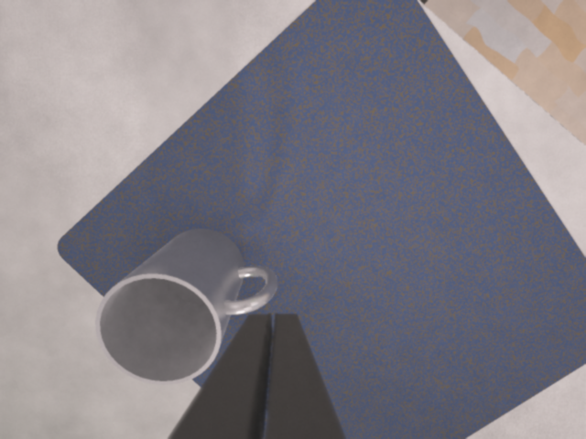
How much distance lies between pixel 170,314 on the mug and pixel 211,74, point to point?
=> 8.7 inches.
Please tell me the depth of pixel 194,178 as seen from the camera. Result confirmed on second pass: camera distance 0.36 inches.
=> It looks closer to 11.8 inches, so I'd double-check that 0.36 inches.
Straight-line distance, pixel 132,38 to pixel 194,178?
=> 5.1 inches.
